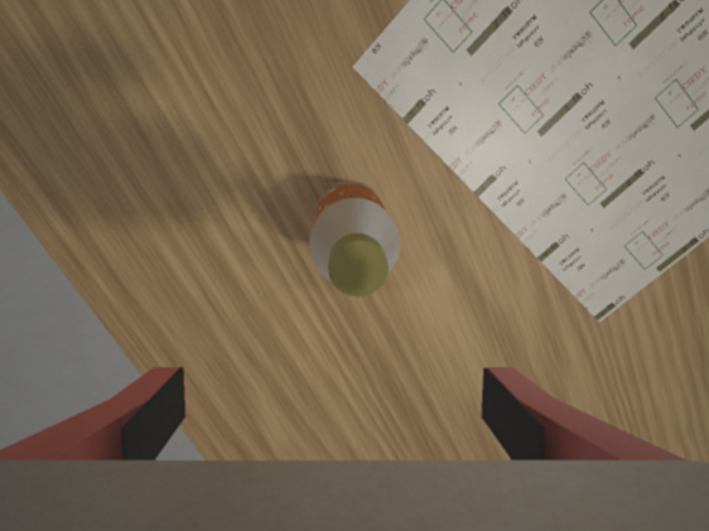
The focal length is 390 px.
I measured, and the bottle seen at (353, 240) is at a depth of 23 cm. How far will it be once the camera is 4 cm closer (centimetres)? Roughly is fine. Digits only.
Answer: 19
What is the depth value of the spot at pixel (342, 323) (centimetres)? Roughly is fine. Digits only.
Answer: 41
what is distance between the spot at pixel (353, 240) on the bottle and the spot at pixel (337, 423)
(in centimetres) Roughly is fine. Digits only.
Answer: 30
